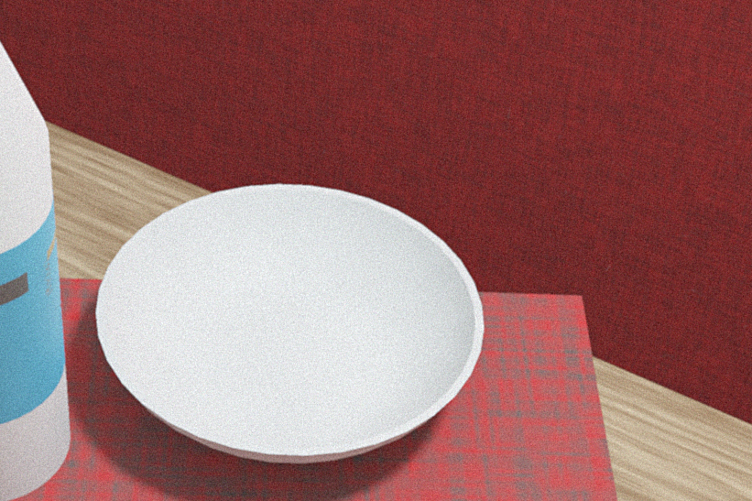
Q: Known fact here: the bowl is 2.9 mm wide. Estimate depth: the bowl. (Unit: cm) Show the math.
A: 2.9 mm can't be right, so I'll go by the picture.
Physical size ≈ 14.2 cm
Opposite edges: (97, 324), (483, 324)
Size in pixels = 483 - 97 = 386 px
Focal length ≈ 1670 px
Depth = focal length · physical size / size in pixels = 1670 · 14.2 / 386 = 61.4 cm
